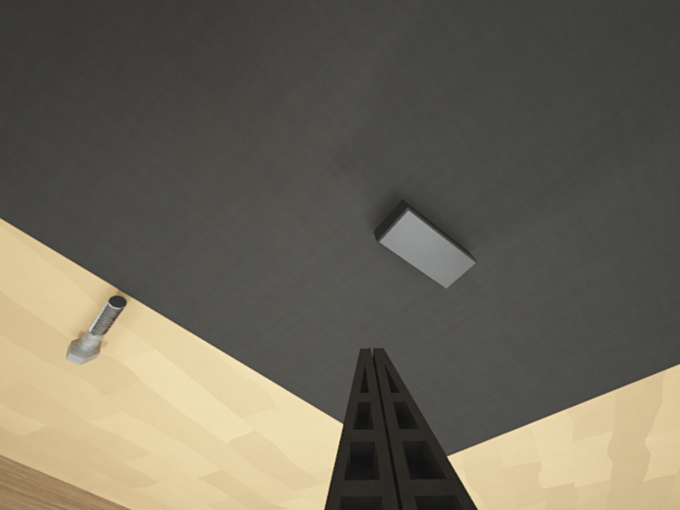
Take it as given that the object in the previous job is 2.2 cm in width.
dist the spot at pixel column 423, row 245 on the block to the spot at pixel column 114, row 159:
15.9 cm.
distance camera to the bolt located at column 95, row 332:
17.3 cm.
